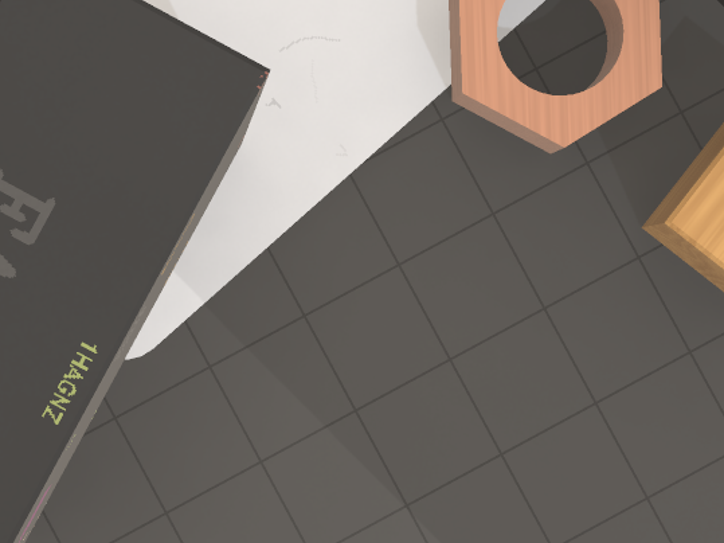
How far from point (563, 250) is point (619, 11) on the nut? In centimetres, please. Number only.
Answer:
5.1
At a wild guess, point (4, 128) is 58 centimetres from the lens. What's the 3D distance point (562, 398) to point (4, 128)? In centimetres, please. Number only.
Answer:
20.3
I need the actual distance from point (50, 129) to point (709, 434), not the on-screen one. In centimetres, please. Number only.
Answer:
21.6
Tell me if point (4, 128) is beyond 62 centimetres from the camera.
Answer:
no
